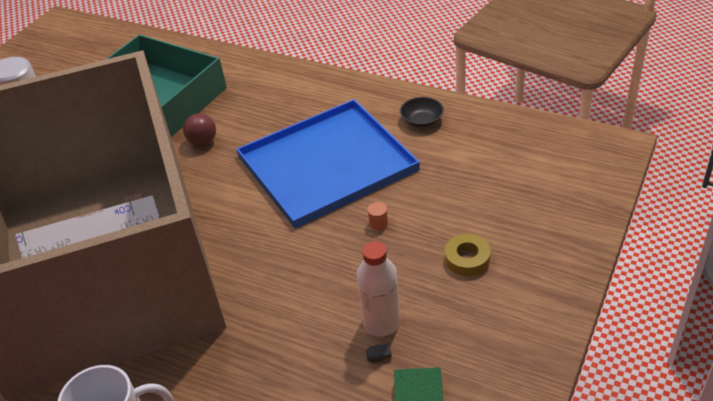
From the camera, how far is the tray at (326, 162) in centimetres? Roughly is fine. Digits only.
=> 137
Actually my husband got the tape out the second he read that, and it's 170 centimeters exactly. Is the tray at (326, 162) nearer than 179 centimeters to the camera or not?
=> yes
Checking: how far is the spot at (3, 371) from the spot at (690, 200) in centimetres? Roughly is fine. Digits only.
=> 237
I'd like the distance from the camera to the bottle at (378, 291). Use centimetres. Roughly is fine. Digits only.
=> 129
